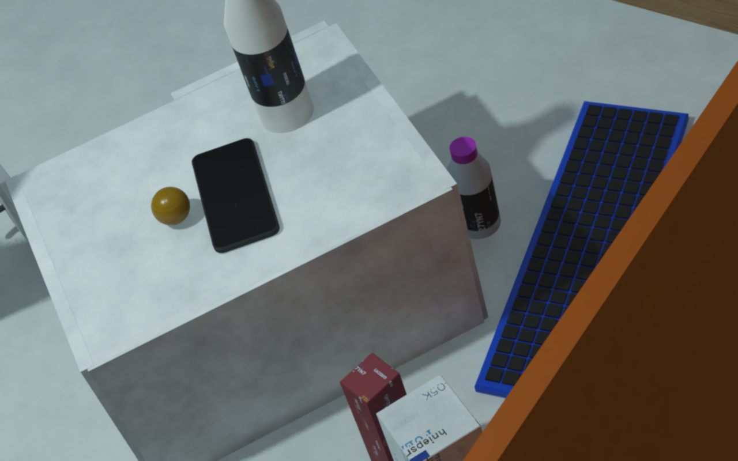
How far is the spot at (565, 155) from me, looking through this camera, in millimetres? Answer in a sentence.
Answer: In camera coordinates, the spot at (565, 155) has a depth of 1623 mm.
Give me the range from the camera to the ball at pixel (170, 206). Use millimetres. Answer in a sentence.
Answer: The z-distance from the camera to the ball at pixel (170, 206) is 1357 mm.
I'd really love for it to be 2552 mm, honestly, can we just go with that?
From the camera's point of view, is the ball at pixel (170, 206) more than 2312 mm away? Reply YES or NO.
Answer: NO
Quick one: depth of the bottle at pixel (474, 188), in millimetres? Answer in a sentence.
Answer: Measured from the camera, the bottle at pixel (474, 188) is 1519 mm away.
